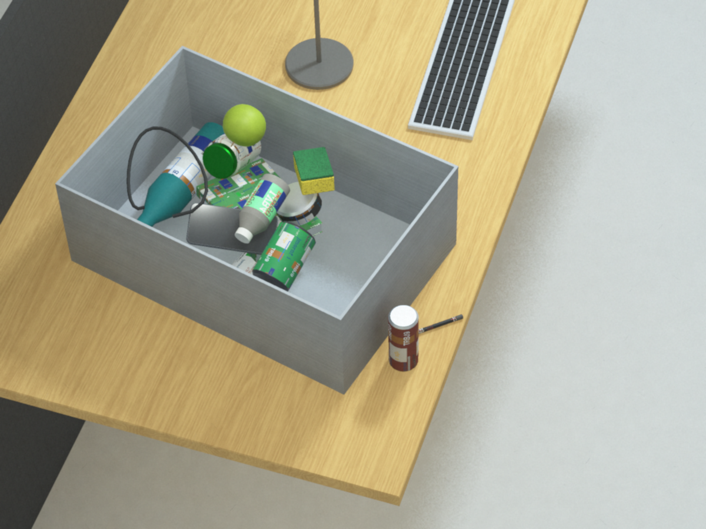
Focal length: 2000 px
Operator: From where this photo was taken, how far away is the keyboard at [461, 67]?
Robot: It's roughly 13.2ft from the lens.
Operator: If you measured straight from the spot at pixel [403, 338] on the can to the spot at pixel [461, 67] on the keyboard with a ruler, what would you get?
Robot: ~2.5ft
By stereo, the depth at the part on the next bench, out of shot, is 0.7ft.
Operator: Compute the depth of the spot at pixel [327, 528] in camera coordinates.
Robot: About 14.3ft.
